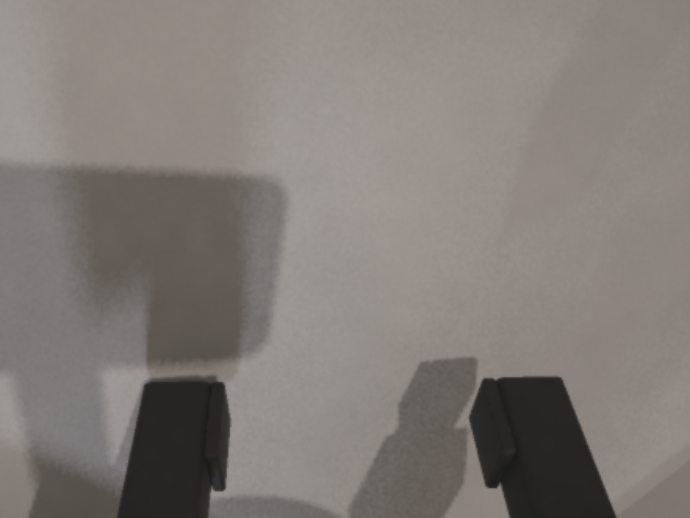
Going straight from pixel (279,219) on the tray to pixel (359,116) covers 0.9 inches.
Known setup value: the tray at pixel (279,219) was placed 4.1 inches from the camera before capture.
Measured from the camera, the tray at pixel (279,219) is 4.1 inches away.
